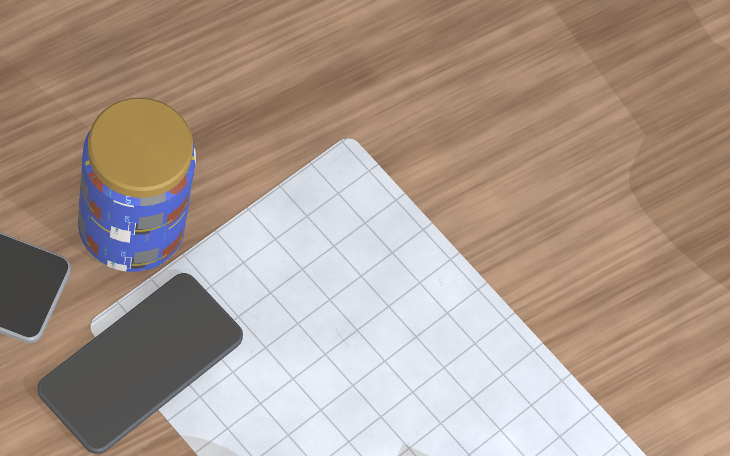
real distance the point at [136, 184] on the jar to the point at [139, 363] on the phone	0.15 metres
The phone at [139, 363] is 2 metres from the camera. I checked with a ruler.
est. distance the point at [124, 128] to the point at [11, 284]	0.17 metres
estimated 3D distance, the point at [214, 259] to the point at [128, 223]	0.11 metres
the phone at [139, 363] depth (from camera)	2 metres
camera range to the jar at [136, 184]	1.91 metres
